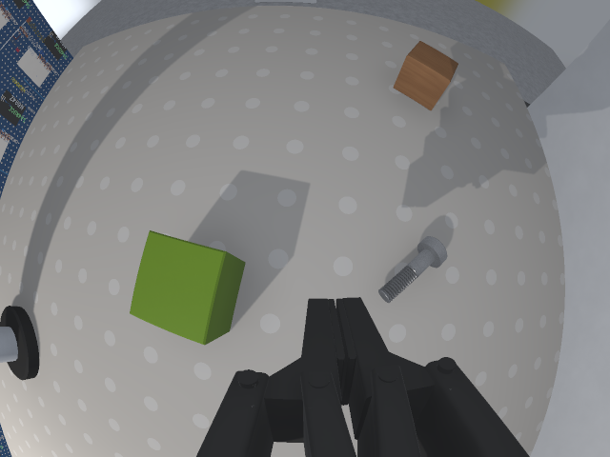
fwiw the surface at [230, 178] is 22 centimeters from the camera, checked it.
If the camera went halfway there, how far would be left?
11 centimeters
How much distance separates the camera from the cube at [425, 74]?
Roughly 21.1 centimeters
